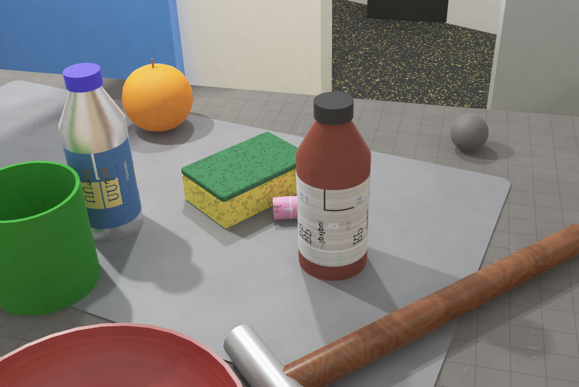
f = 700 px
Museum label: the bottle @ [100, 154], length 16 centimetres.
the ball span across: 3.9 centimetres
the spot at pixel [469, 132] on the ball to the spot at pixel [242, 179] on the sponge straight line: 24.9 centimetres
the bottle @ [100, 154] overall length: 16 centimetres
